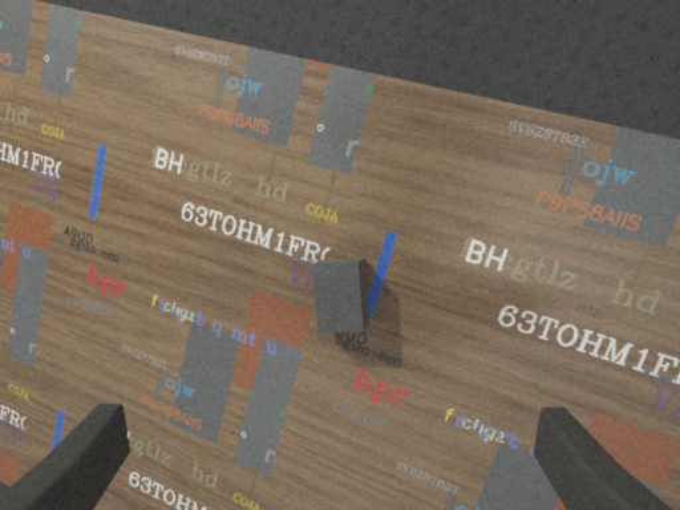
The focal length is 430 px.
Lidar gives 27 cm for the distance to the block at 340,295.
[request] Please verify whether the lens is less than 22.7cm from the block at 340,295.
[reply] No
